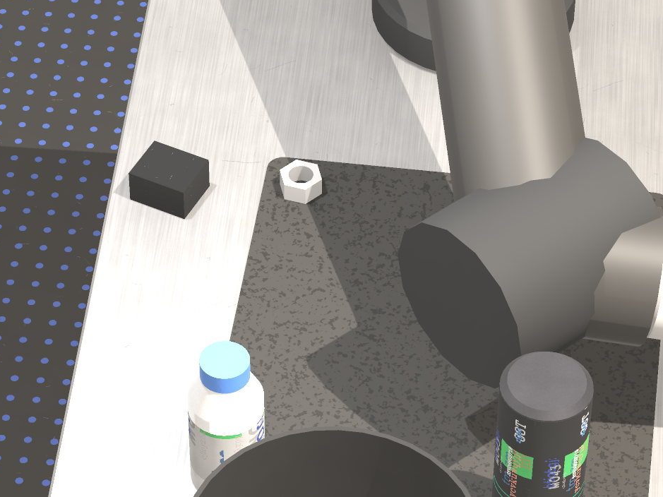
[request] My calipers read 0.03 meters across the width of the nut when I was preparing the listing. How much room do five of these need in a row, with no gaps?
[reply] 0.15 meters
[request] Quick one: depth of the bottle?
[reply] ~1.91 meters
